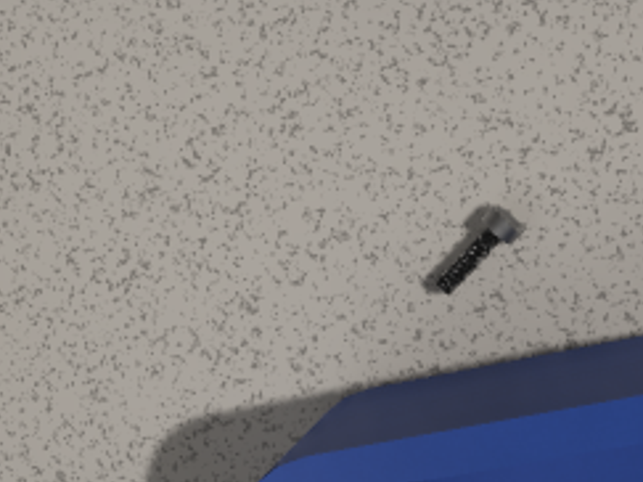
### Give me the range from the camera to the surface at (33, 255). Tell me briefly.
It's 26 centimetres away.

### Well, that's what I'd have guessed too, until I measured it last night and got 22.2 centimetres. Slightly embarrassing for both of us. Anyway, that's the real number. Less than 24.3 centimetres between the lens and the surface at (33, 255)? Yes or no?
yes

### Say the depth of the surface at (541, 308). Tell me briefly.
That's 19.9 centimetres.

